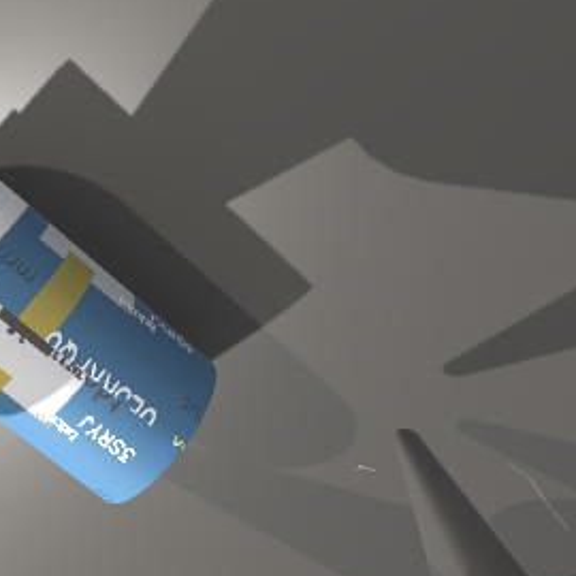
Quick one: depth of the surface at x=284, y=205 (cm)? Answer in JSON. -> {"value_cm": 13.1}
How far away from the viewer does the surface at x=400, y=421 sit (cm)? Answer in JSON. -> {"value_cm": 15.8}
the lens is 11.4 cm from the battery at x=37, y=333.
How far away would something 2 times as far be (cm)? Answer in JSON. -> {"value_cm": 22.8}
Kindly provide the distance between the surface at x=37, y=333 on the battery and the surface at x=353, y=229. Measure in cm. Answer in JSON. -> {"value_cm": 6}
